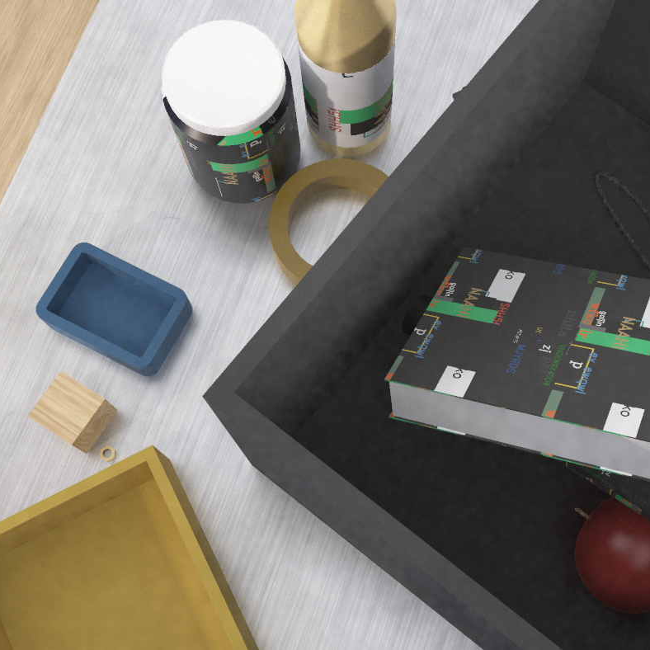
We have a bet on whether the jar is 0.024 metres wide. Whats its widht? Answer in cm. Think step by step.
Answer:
Distance ≈ 65.4 cm
Edge pixels: (174, 130), (292, 91)
Size in the image = √((292 − 174)² + (130 − 91)²) = 124 px
Focal length ≈ 990 px
Physical size = distance × size in the image ÷ focal length = 65.4 × 124 ÷ 990 = 8.2 cm
